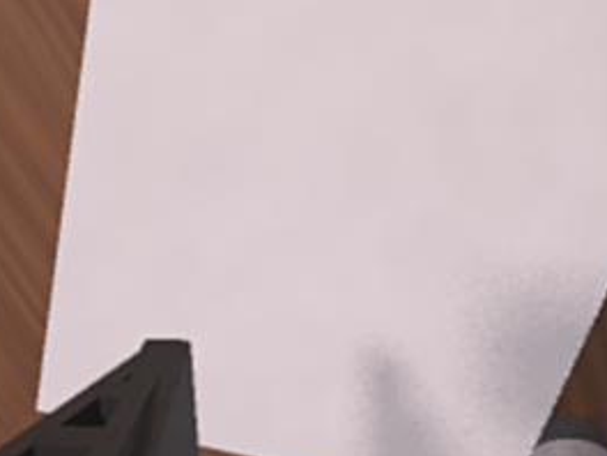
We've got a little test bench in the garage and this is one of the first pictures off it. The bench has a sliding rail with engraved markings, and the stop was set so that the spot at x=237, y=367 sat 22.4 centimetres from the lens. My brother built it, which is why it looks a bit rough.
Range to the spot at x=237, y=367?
Based on your figure, 22.4 centimetres.
